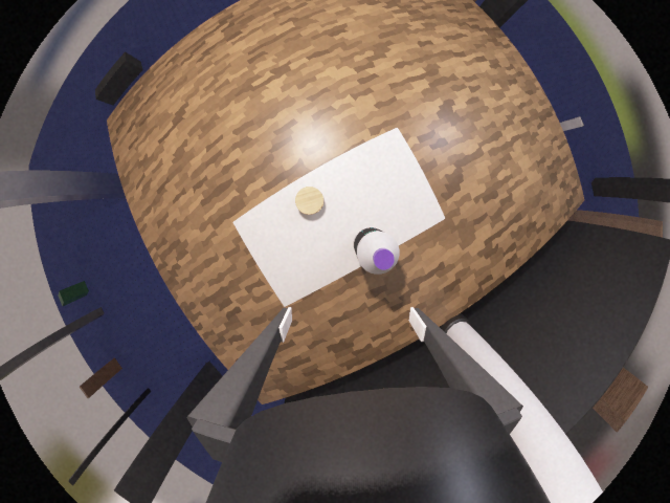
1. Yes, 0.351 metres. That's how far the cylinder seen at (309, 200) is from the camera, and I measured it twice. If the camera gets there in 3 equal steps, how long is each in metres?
0.117 metres
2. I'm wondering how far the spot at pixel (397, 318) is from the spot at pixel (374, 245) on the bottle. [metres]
approx. 0.201 metres
